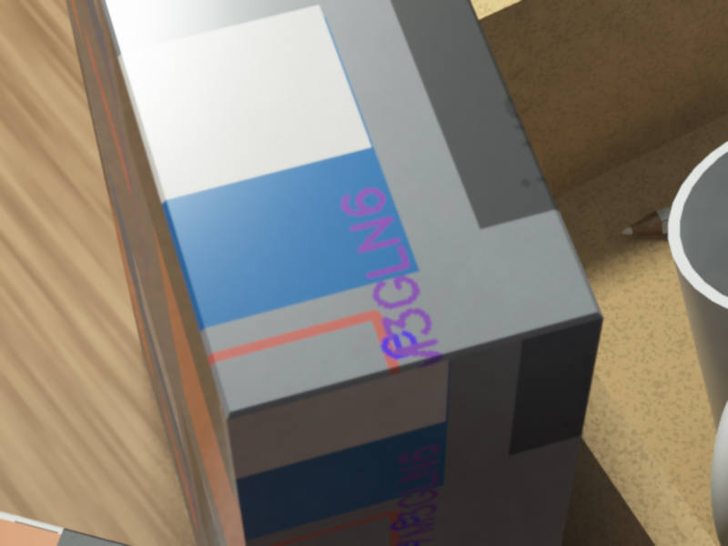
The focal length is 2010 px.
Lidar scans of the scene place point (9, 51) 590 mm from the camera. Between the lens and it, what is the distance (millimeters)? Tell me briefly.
The depth at point (9, 51) is 590 mm.

